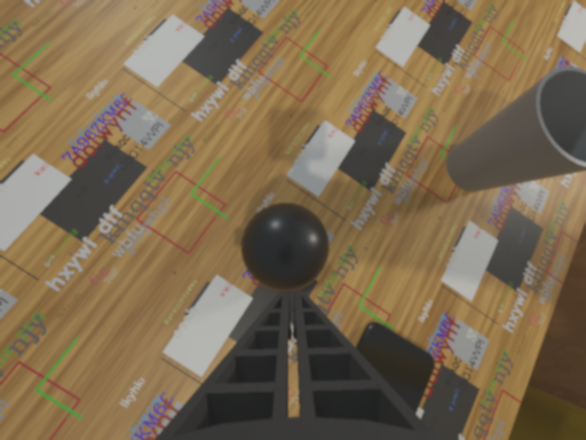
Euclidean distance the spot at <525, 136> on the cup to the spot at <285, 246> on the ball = 7.4 inches.
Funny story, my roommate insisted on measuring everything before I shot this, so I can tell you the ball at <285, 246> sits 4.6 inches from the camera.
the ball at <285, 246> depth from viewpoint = 4.6 inches.
